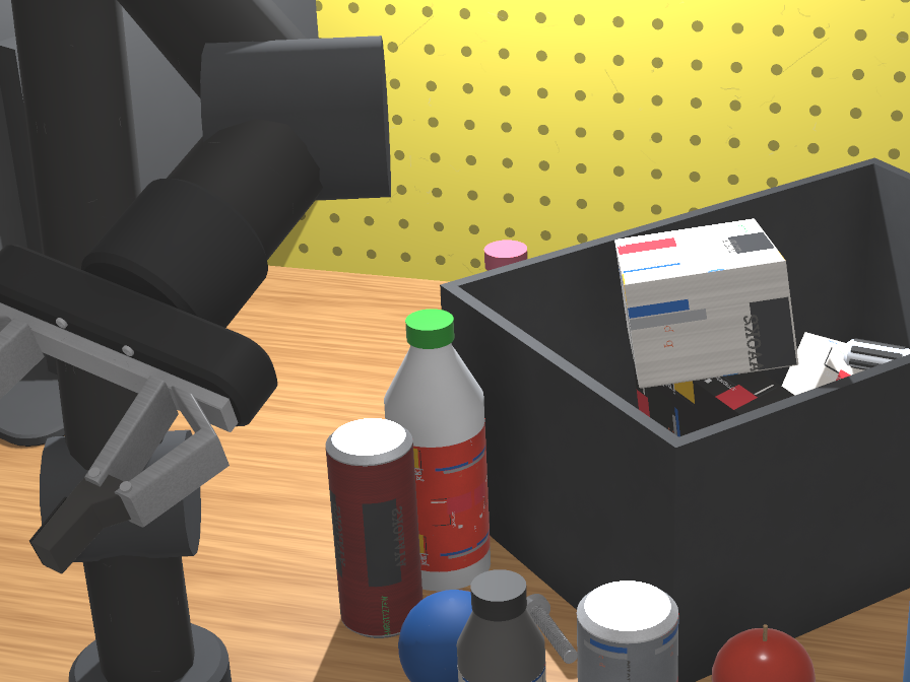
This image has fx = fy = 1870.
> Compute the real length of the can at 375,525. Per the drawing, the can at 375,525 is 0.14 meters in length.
0.14 meters
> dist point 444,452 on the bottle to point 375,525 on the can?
0.071 meters
